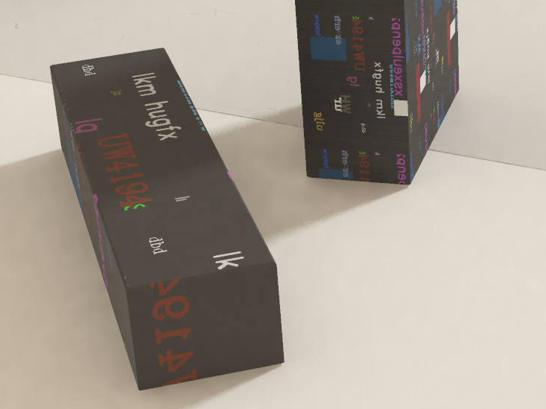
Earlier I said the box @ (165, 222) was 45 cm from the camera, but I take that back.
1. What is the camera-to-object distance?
53 cm
